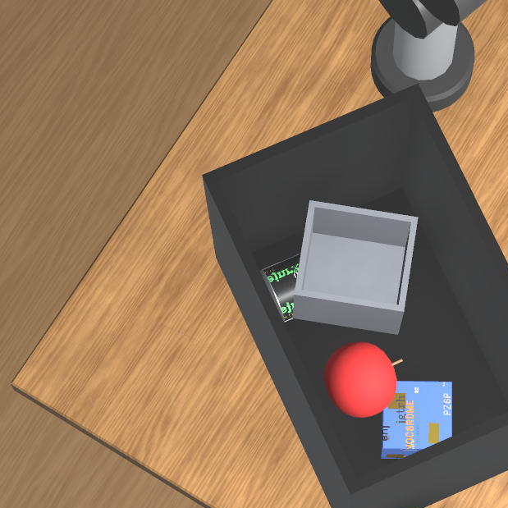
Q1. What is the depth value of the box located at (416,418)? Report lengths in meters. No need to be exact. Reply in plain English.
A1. 1.8 m or so.

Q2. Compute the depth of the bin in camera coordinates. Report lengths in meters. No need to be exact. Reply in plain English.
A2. It's roughly 1.8 m from the lens.

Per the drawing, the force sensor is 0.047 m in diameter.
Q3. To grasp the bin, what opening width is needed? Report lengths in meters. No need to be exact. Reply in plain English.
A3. Just about 0.1 m.

